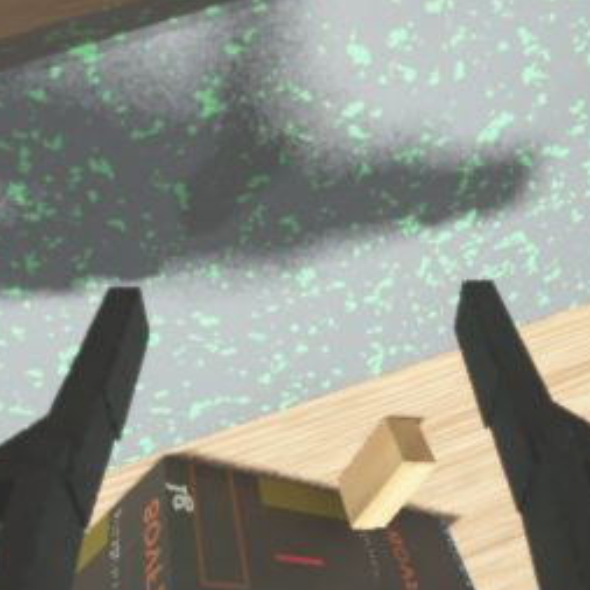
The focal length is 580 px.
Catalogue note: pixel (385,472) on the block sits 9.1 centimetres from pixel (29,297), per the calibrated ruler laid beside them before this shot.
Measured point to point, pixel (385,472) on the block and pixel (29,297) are 9.1 centimetres apart.
